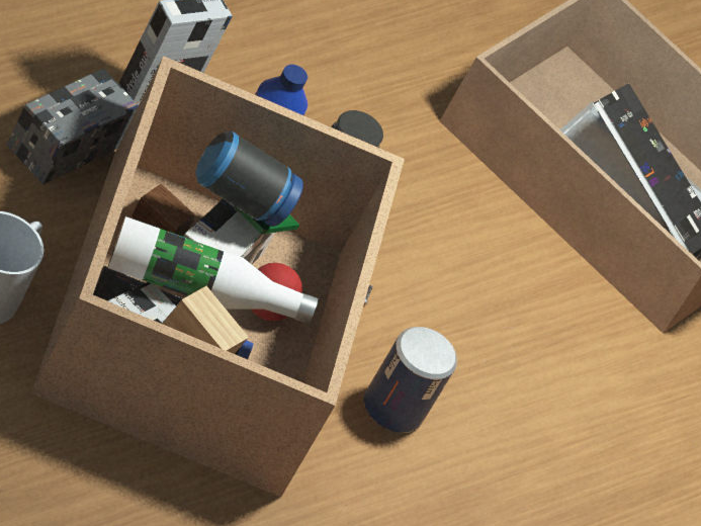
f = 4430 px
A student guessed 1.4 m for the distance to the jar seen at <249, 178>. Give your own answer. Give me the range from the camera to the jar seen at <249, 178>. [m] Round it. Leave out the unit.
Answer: 5
